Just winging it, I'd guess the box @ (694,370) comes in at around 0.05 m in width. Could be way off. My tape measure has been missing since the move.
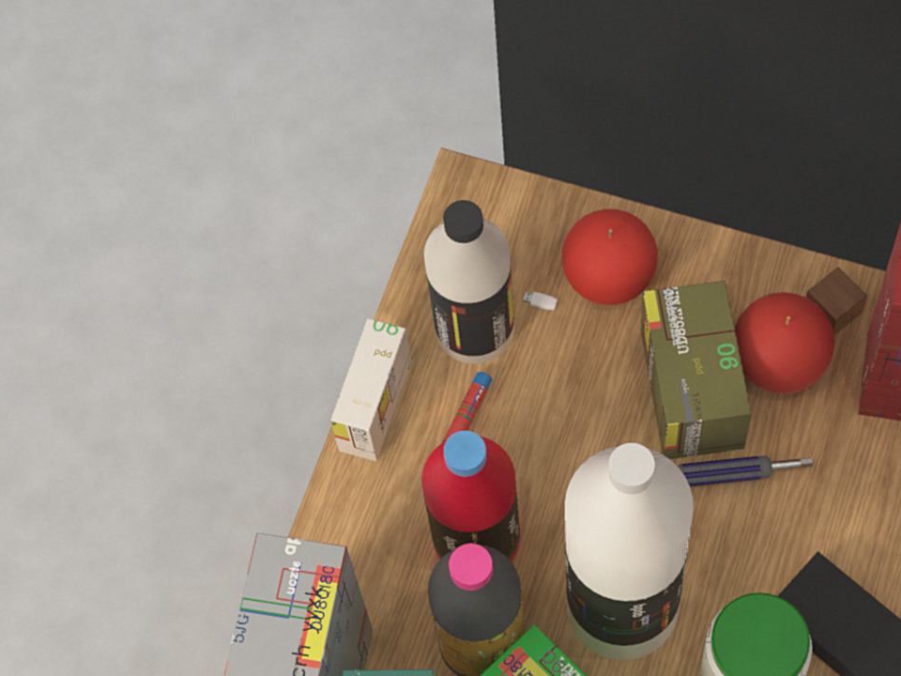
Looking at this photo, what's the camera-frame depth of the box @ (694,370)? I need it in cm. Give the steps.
Real size ≈ 7.4 cm
Edges: (648, 378), (741, 361)
Size in the image = √((741 - 648)² + (378 - 361)²) = 95 px
Focal length ≈ 2110 px
Depth = focal length · real size / size in the image = 2110 · 7.4 / 95 = 164.4 cm
